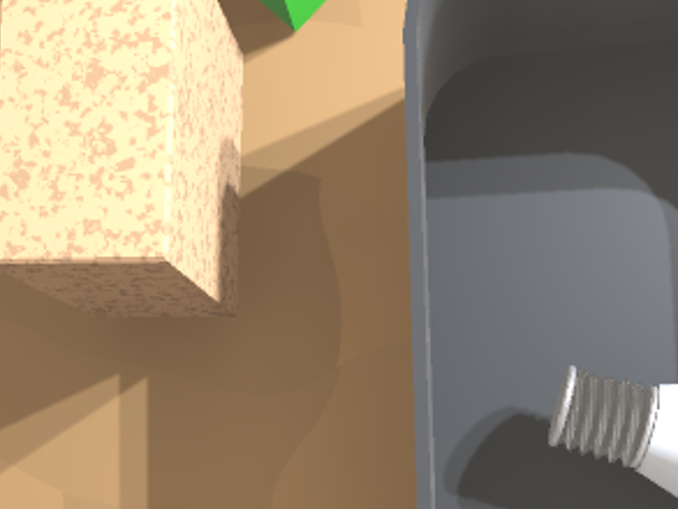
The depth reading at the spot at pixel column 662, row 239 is 9.3 inches.
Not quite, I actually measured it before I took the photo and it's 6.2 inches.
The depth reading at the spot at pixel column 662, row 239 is 6.2 inches.
